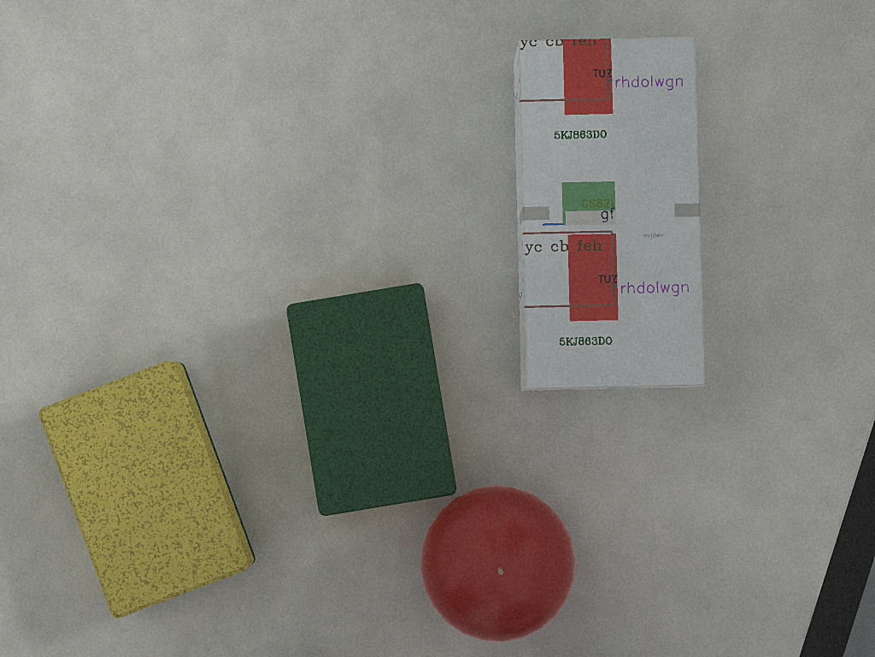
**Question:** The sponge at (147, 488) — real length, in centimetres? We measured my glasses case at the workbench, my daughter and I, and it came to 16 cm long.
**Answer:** ~11 cm

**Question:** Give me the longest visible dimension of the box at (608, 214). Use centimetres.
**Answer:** ~17 cm

